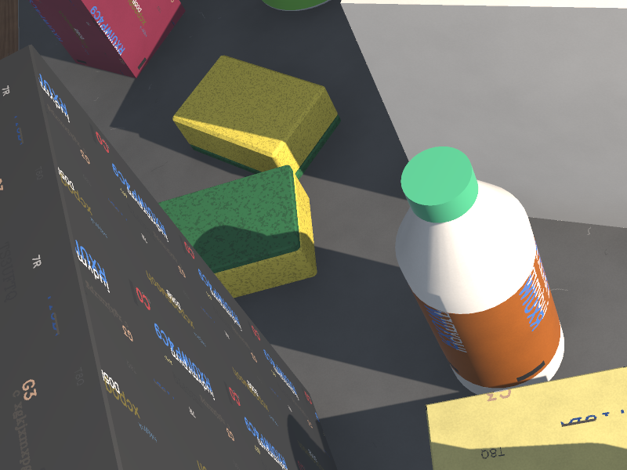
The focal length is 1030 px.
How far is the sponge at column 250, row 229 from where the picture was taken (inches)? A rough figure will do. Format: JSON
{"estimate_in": 24}

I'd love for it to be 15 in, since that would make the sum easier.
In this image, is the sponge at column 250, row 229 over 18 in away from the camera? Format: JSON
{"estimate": true}

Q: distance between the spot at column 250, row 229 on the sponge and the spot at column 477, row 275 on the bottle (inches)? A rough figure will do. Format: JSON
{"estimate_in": 8}

